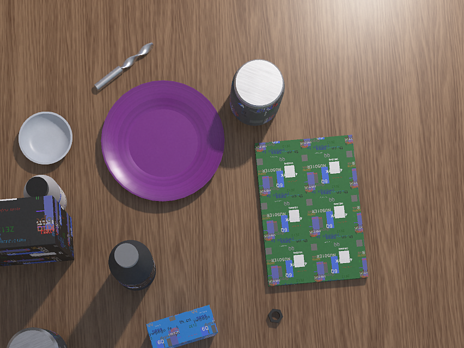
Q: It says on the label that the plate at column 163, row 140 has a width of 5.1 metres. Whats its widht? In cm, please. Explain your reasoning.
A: 5.1 metres can't be right, so I'll go by the picture.
Distance: about 153.2 cm
Edges: (119, 97), (205, 183)
Size in the image = sqrt((205 - 119)^2 + (183 - 97)^2) = 122 px
Focal length: about 1020 px
True size = distance * size in the image / focal length = 153.2 * 122 / 1020 = 18.3 cm
